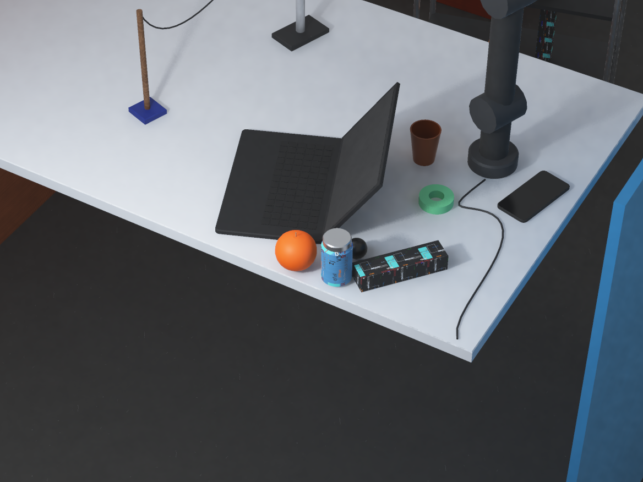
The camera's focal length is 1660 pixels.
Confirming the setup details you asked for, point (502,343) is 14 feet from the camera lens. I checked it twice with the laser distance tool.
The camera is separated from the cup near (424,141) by 11 feet.
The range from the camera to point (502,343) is 14 feet.
